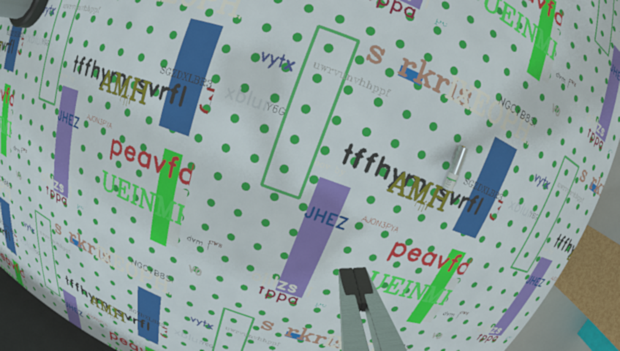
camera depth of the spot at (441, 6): 22.3 centimeters
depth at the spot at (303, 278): 29.9 centimeters
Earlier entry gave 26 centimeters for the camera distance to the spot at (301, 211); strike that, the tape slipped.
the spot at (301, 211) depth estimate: 27.8 centimeters
